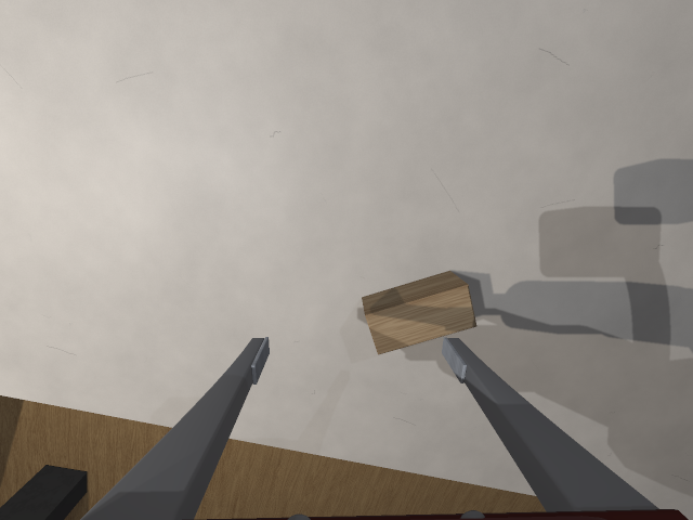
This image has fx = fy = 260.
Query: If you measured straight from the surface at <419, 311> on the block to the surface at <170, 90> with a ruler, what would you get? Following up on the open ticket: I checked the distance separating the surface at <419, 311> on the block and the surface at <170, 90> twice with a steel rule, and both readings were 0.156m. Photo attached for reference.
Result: It's 0.156m, as stated.
